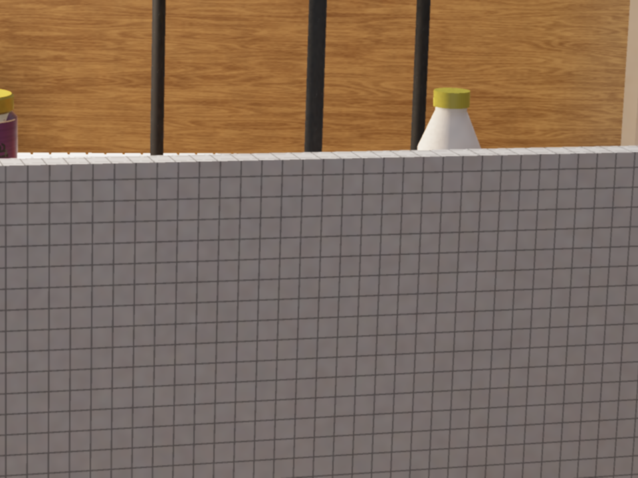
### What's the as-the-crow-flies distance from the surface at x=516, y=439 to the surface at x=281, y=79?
150.4 inches

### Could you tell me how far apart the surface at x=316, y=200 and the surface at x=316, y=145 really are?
14.8 inches

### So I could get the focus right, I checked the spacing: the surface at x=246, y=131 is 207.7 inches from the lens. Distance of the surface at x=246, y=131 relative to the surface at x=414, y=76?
127.6 inches

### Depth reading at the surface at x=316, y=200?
47.1 inches

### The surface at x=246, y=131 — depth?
207.7 inches

